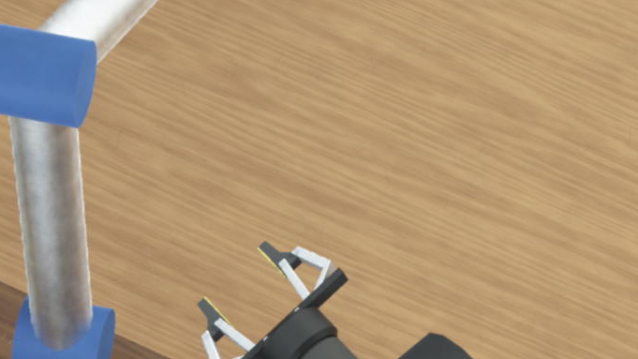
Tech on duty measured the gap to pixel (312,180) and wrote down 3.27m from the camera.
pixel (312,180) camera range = 3.27m
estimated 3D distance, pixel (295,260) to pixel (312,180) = 1.01m
